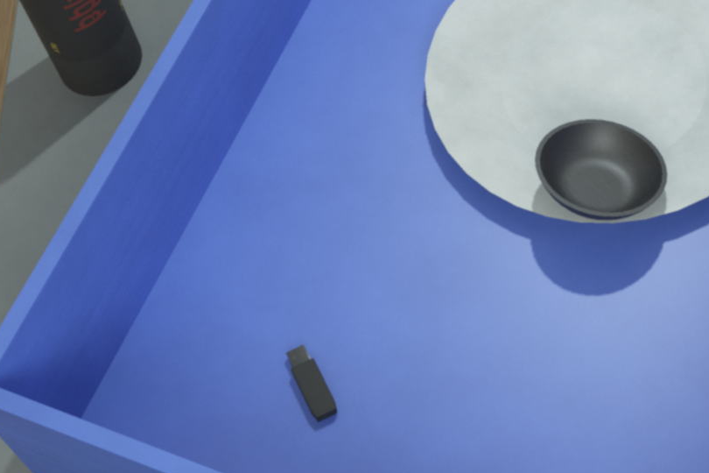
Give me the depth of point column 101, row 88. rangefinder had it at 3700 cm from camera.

I think there's been a mix-up: it looks like 103.7 cm, not 3700 cm.

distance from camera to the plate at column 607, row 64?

approx. 98.6 cm

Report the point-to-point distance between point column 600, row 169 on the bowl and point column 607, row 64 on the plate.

approx. 9 cm

